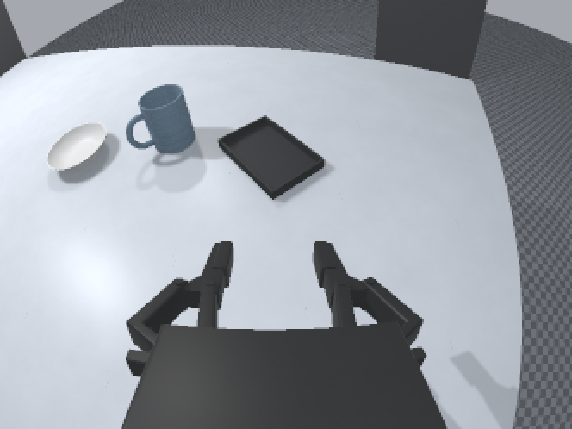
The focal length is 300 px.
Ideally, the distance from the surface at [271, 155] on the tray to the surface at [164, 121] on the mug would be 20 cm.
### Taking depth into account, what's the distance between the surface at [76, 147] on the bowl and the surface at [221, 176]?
Straight line: 31.2 cm.

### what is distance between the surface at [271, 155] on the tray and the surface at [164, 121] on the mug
I get 16.3 cm.

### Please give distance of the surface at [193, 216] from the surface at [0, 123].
Roughly 76.5 cm in a straight line.

